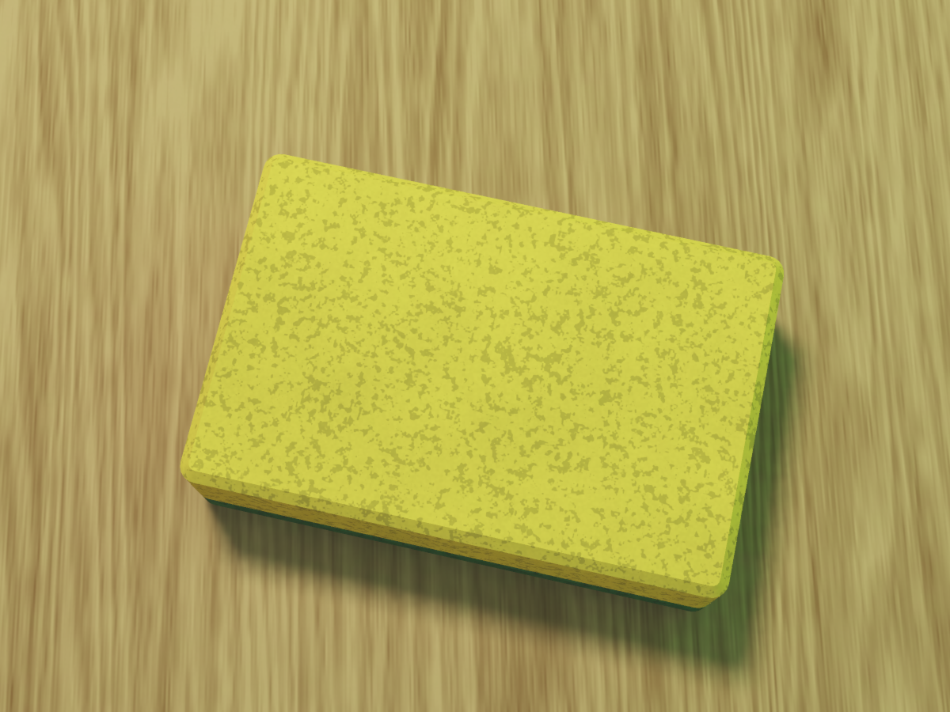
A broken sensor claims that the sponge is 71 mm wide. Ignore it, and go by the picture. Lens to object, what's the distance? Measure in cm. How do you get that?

Physical span ~ 7.2 cm
Endpoints: (447, 556), (521, 204)
Span in pixels = sqrt((521 - 447)**2 + (556 - 204)**2) = 360 px
Focal length ~ 1500 px
Depth = focal length * physical span / span in pixels = 1500 * 7.2 / 360 = 30.0 cm
